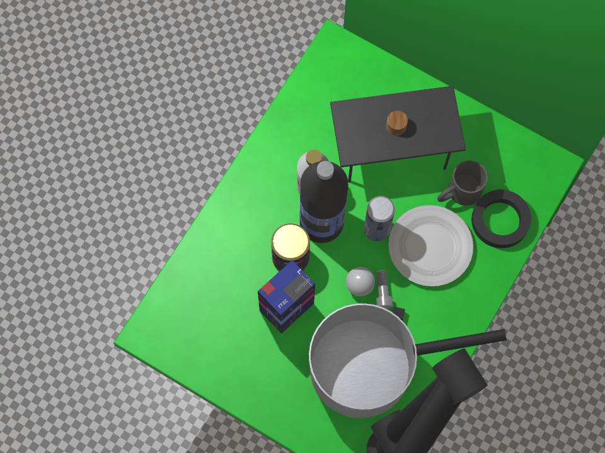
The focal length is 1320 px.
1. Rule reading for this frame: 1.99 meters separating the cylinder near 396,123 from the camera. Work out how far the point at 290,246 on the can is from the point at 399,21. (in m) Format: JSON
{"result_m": 0.49}
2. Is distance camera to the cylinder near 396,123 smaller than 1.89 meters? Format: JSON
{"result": false}
